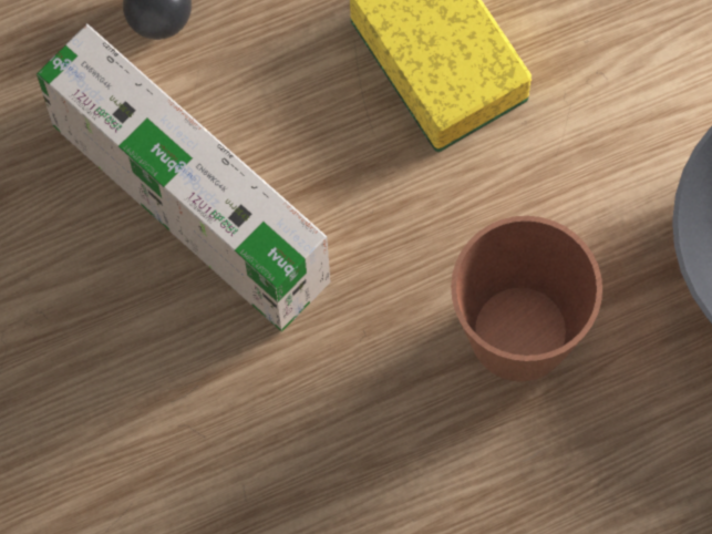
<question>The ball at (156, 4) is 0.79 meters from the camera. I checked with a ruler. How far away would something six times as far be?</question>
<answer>That comes to 4.74 meters.</answer>
